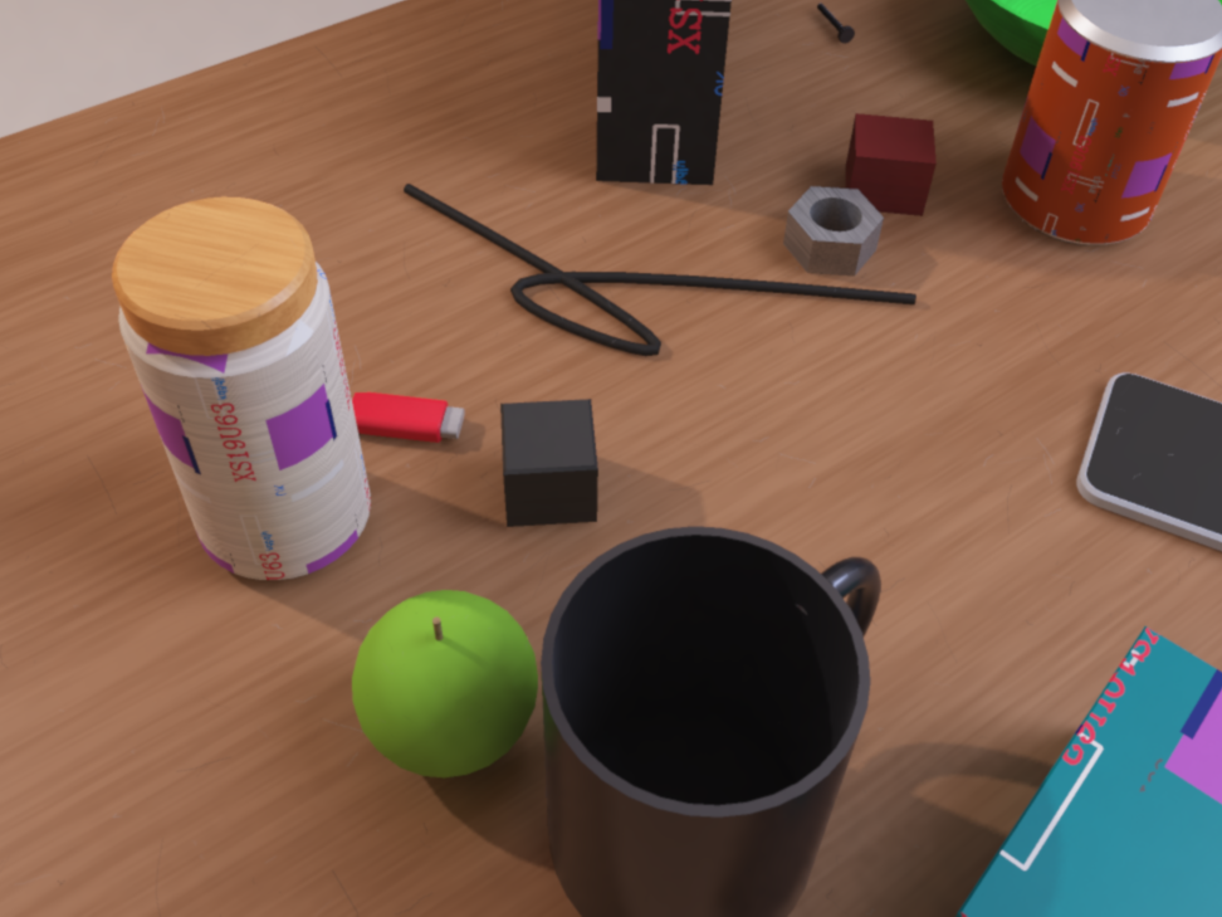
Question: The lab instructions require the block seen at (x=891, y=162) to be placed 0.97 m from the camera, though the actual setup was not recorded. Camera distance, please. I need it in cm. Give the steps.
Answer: True size ~ 4.1 cm
Opposite edges: (847, 160), (934, 169)
Size in pixels = sqrt((934 - 847)**2 + (169 - 160)**2) = 87 px
Focal length ~ 1300 px
Depth = focal length * true size / size in pixels = 1300 * 4.1 / 87 = 61.3 cm
